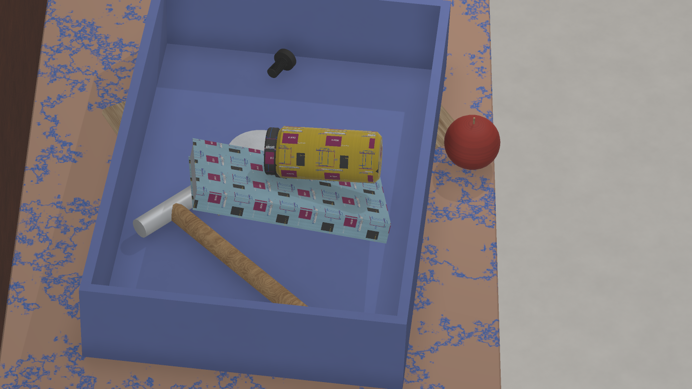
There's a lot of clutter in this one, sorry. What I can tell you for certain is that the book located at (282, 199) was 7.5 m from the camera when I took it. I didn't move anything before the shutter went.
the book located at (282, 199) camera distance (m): 7.5
